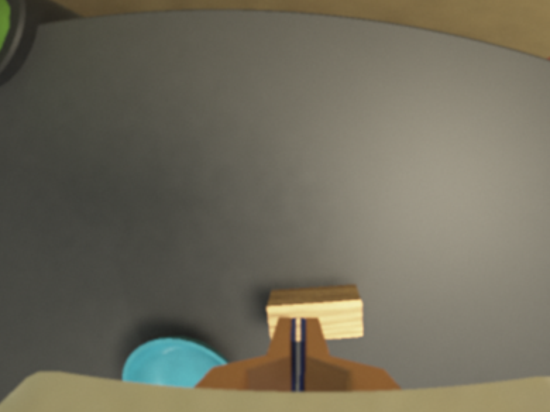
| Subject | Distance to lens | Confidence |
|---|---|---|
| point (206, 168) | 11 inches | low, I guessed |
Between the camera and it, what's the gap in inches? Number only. 9.8
